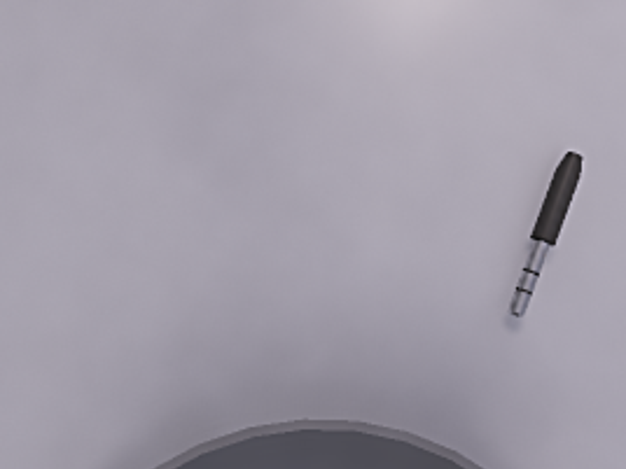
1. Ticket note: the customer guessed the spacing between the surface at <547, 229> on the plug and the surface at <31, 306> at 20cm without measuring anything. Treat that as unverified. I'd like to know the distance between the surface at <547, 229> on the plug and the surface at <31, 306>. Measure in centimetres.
18.8cm
